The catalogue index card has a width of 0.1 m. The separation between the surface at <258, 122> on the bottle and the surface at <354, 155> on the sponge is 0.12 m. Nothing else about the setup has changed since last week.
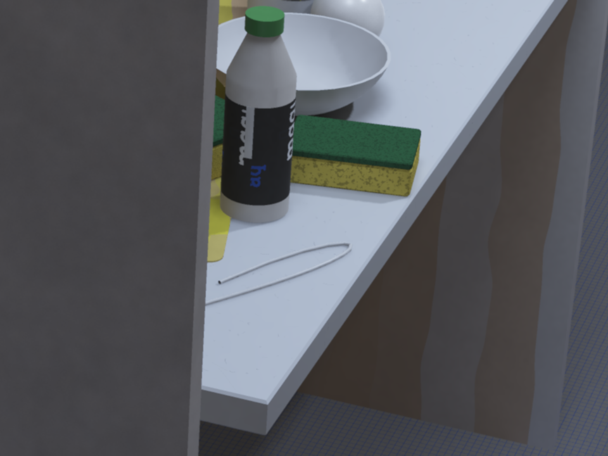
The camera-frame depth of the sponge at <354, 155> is 2.1 m.
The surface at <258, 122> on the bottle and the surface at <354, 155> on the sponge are 0.12 m apart.
